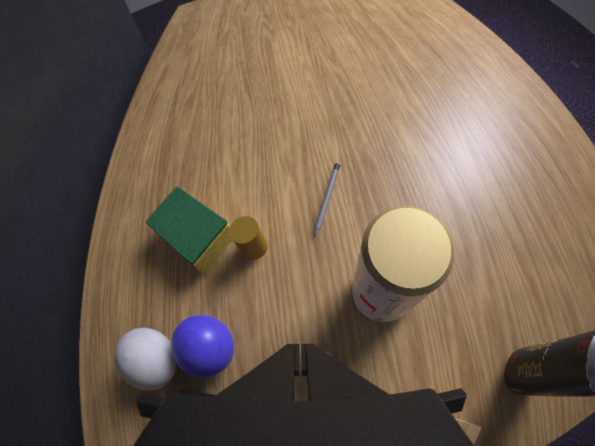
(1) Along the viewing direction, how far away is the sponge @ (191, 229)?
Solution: Estimated at 0.31 m.
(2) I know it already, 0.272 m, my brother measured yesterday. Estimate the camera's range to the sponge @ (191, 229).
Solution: Depth: 0.272 m.
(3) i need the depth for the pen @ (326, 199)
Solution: 0.3 m from the camera.
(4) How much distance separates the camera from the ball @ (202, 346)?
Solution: The camera is 0.2 m from the ball @ (202, 346).
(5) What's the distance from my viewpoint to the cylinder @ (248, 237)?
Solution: The depth is 0.252 m.
